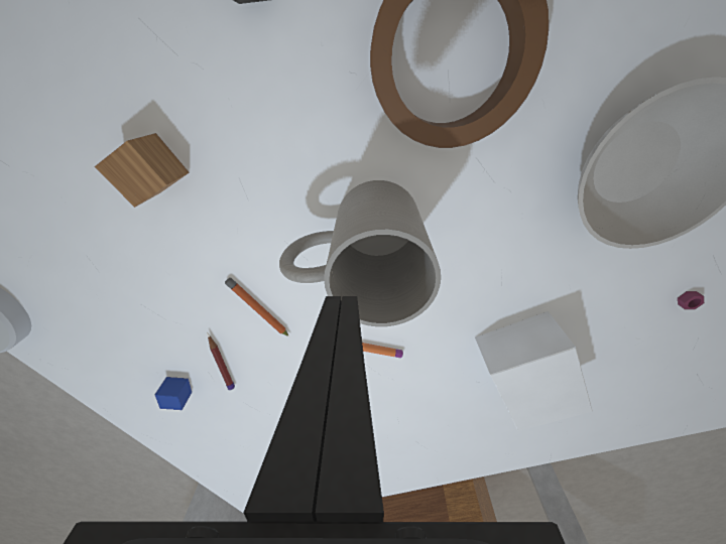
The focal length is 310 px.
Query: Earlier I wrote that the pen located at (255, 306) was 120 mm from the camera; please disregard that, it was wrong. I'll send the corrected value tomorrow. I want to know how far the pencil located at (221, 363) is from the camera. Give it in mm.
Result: Roughly 345 mm from the viewpoint.
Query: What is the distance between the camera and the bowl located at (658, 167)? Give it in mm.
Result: Roughly 233 mm from the viewpoint.
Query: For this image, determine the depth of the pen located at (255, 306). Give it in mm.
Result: Maybe 302 mm.
